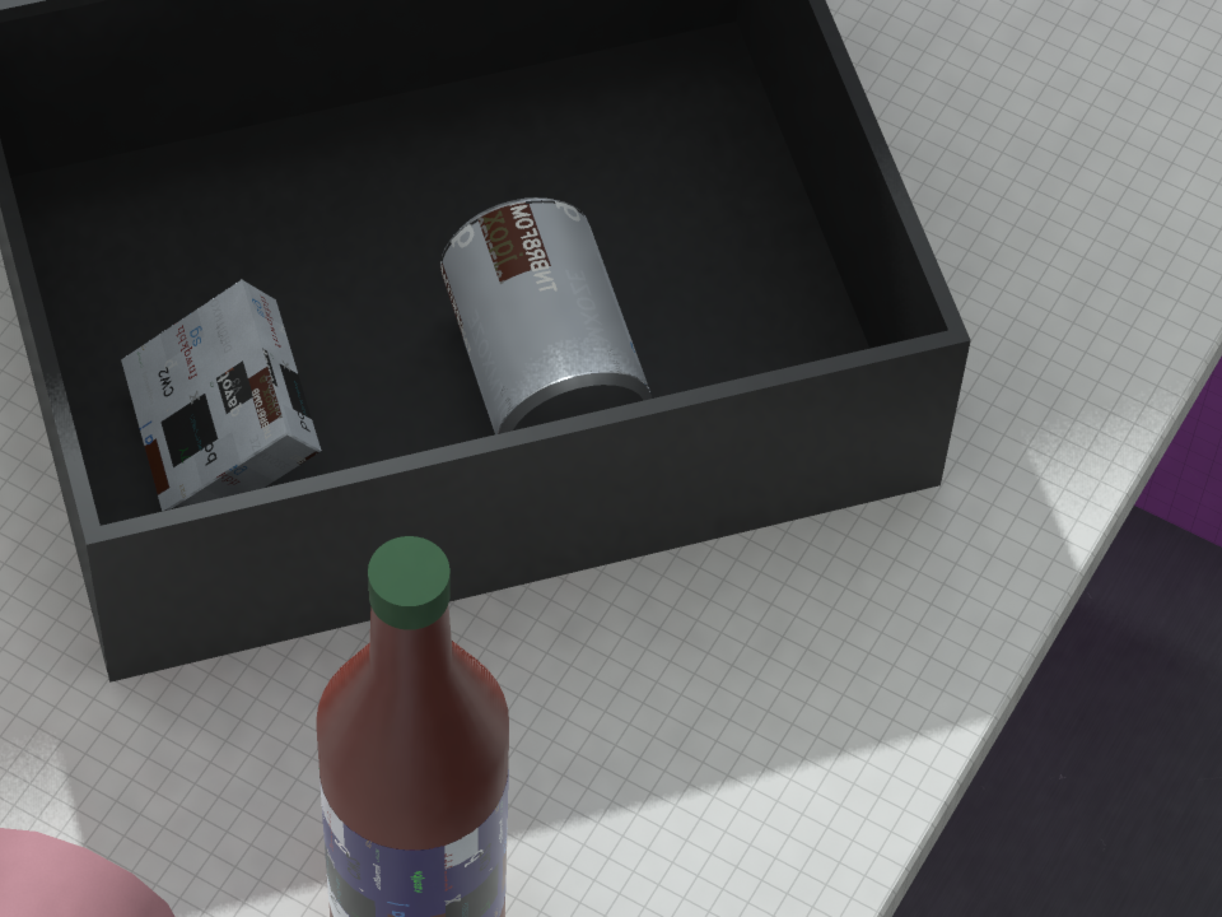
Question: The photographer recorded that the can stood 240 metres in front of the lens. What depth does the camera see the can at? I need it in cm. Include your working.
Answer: 240 metres can't be right, so I'll go by the picture.
Actual size ≈ 7.3 cm
Edges: (463, 338), (611, 289)
Size in pixels = √((611 − 463)² + (338 − 289)²) = 156 px
Focal length ≈ 3580 px
Depth = focal length × actual size ÷ size in pixels = 3580 × 7.3 ÷ 156 = 167.5 cm
